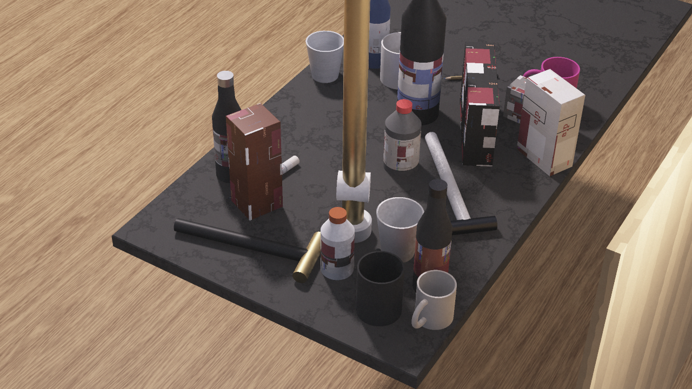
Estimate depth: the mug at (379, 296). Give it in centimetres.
189
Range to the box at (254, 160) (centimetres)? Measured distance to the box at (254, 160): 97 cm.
97
